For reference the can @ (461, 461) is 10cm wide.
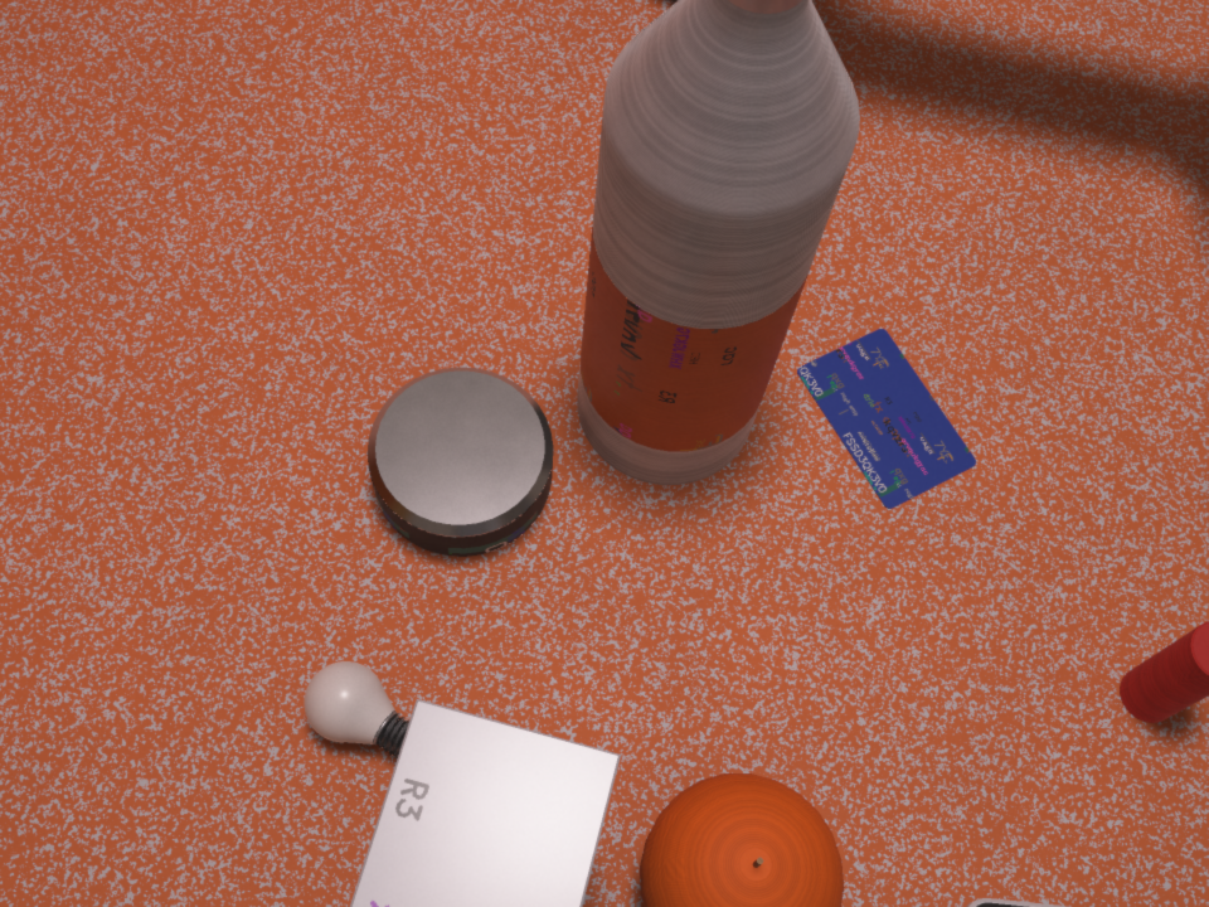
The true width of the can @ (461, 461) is 10cm.
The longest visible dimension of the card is 10.1cm.
